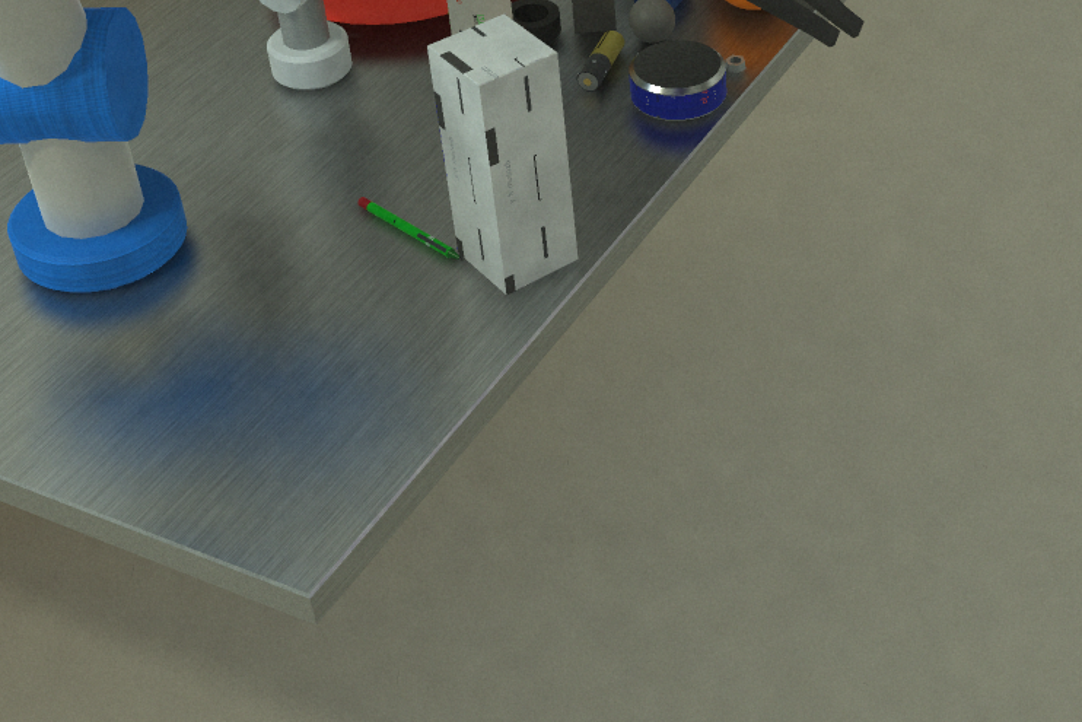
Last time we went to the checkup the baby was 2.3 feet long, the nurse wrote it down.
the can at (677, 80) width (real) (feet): 0.3
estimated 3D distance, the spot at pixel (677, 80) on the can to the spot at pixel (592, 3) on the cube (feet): 0.5
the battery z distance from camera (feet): 5.7
